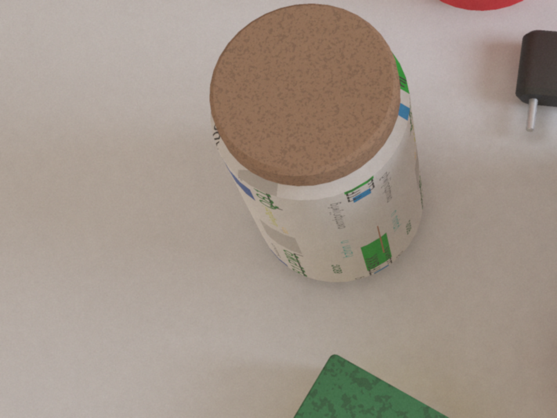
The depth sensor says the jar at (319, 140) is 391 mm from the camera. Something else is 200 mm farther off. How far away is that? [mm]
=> 591 mm
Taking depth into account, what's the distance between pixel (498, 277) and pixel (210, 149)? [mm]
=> Roughly 135 mm
